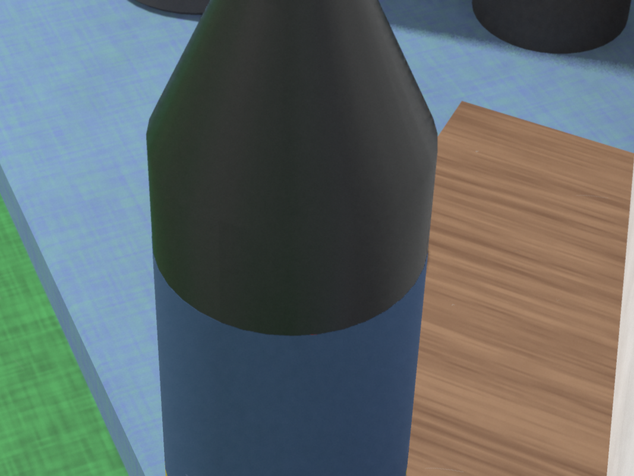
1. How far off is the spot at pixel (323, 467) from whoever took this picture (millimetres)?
462
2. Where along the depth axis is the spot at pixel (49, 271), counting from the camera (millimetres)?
661
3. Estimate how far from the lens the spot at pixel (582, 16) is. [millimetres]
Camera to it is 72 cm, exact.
720
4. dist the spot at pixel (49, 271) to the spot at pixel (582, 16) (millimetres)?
262
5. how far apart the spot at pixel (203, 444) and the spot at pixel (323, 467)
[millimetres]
33
